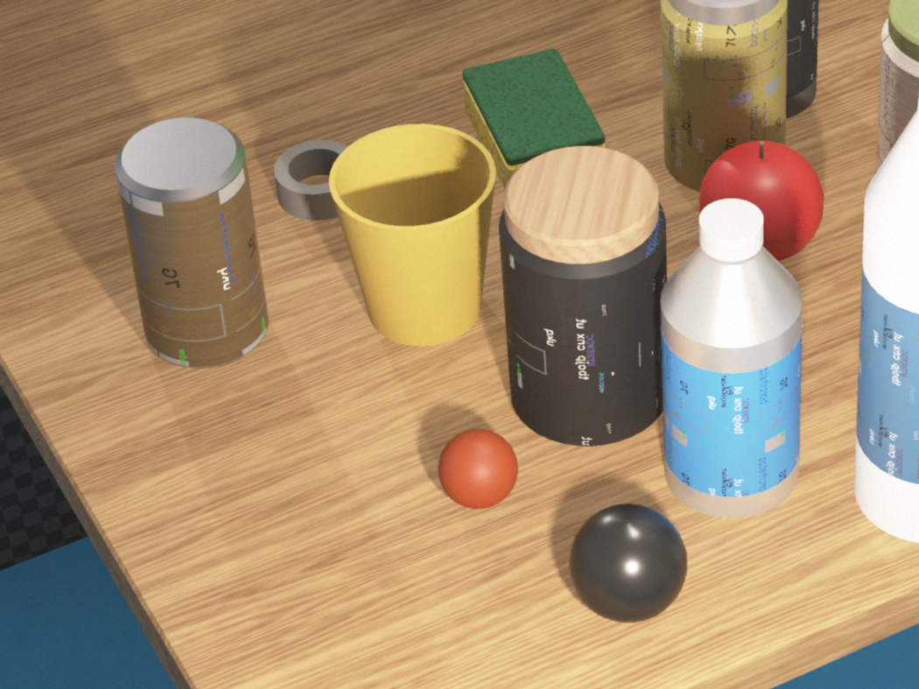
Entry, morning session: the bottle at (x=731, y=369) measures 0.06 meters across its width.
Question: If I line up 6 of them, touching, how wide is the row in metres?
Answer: 0.36

